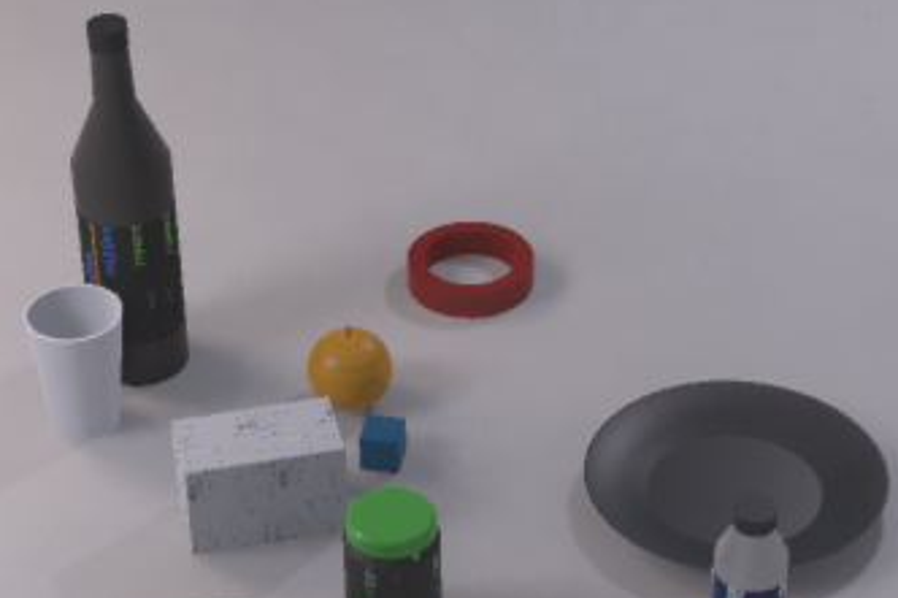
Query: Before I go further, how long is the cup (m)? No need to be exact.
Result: 0.1 meters
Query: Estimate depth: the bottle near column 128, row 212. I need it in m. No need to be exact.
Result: 2 meters
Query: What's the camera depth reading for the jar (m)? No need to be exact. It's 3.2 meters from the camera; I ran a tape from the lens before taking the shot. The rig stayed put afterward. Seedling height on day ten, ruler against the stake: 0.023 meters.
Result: 3.2 meters
